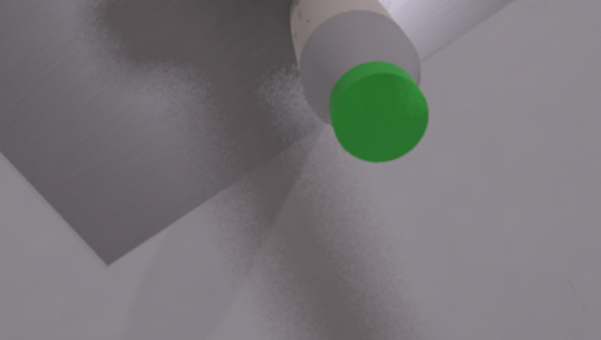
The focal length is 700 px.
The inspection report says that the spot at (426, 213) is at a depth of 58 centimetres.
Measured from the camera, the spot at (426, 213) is 58 centimetres away.
